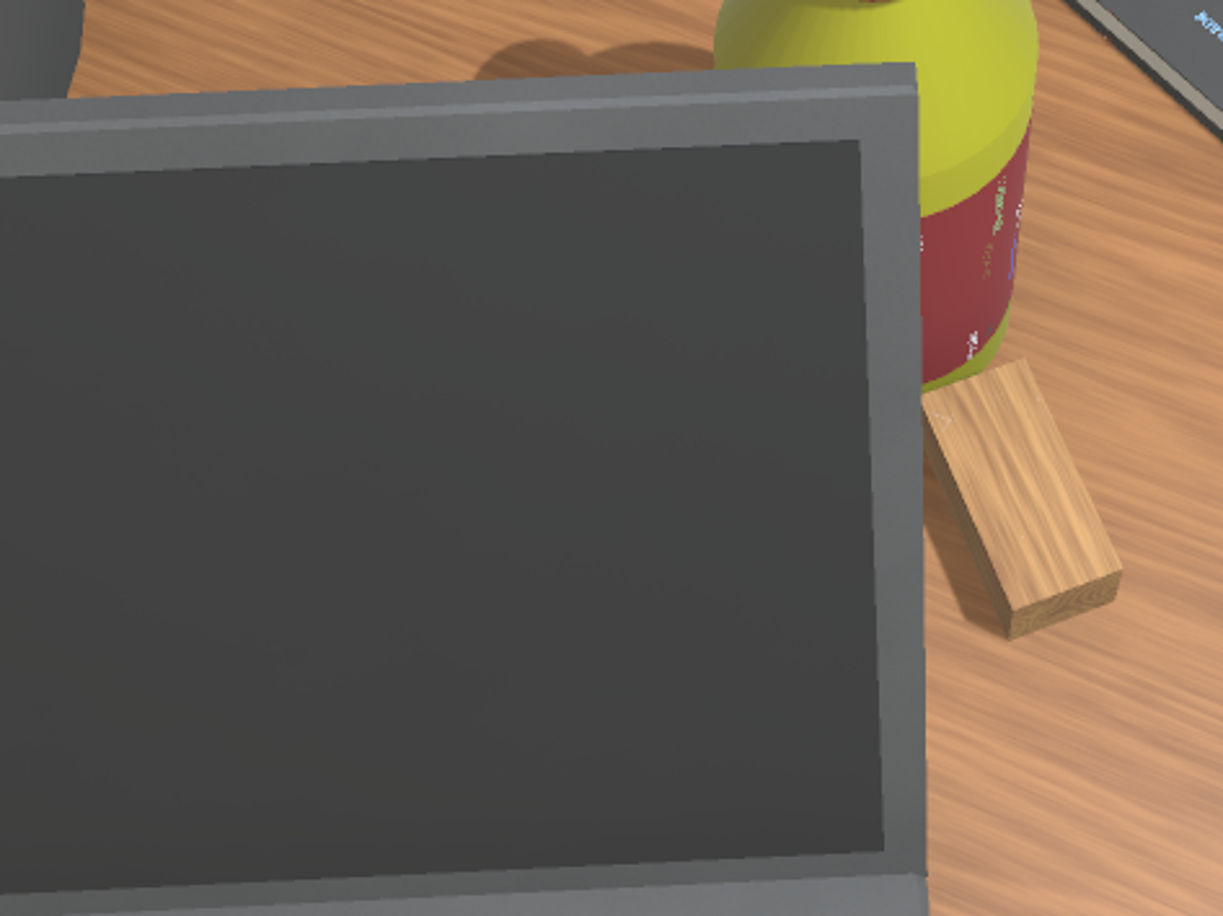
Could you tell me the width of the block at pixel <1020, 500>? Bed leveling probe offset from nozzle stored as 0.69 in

1.2 in

